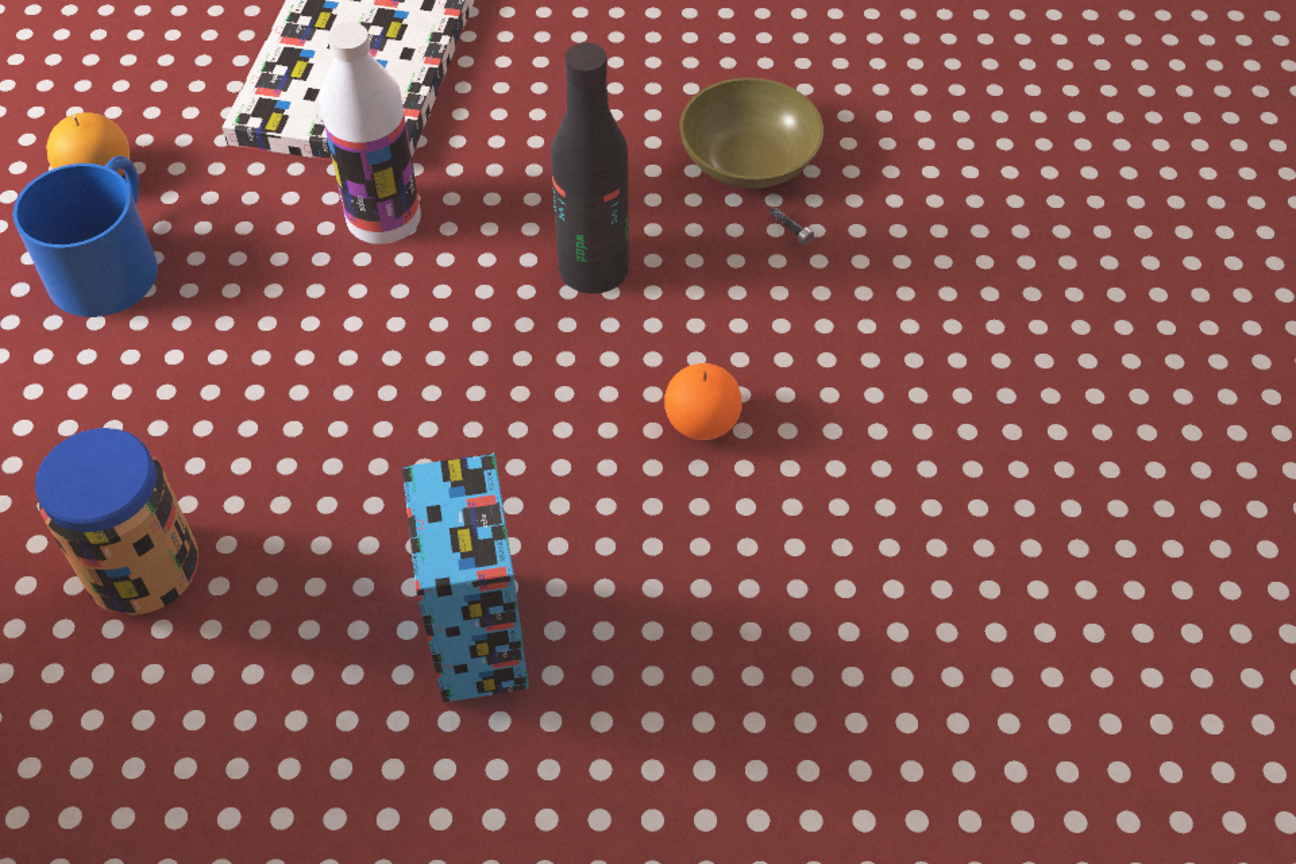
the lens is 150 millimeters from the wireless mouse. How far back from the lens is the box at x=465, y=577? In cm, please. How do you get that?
Actual size ≈ 5.9 cm
Opposite edges: (416, 585), (511, 571)
Size in pixels = √((511 - 416)² + (585 - 571)²) = 96 px
Focal length ≈ 1550 px
Depth = focal length · actual size / size in pixels = 1550 · 5.9 / 96 = 95.3 cm
